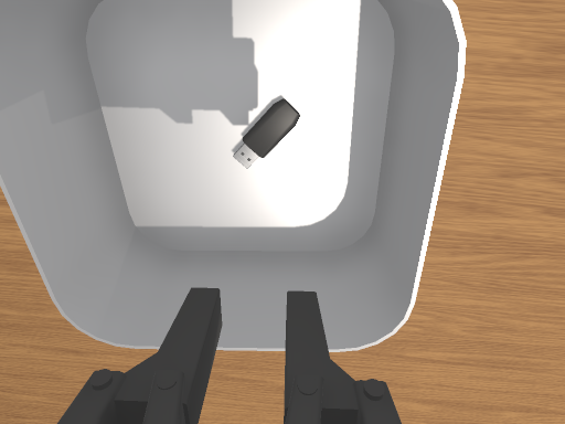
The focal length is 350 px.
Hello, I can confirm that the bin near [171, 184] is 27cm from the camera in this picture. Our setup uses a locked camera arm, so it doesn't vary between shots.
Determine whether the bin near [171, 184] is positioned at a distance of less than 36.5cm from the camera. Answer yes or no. yes
